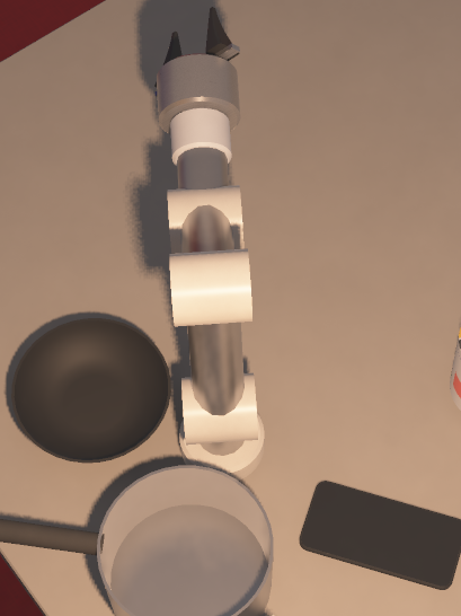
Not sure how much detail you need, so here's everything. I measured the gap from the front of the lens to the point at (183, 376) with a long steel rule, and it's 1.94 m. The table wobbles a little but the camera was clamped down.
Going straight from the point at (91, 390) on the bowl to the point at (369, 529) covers 0.33 m.
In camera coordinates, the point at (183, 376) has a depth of 1.94 m.
